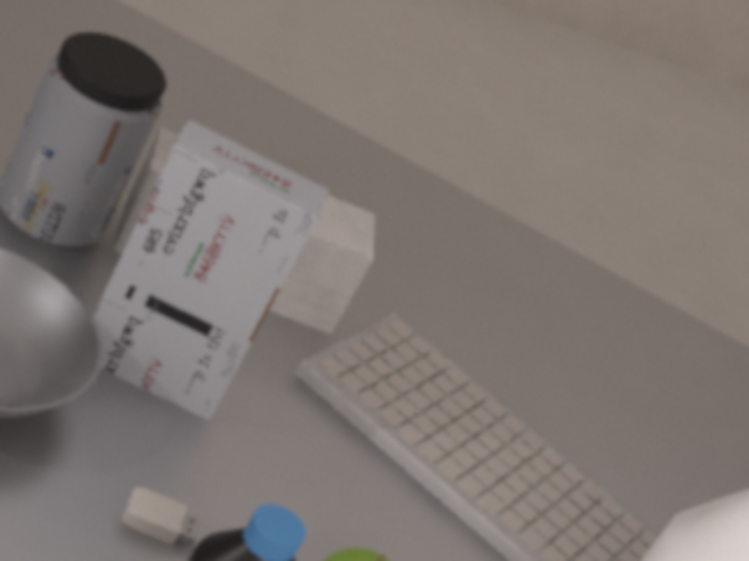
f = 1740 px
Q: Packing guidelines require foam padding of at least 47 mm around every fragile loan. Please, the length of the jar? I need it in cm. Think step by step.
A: Distance ~ 122.3 cm
Edges: (35, 238), (125, 42)
Span in pixels = sqrt((125 - 35)**2 + (238 - 42)**2) = 216 px
Physical span = distance * span in pixels / focal length = 122.3 * 216 / 1740 = 15.2 cm
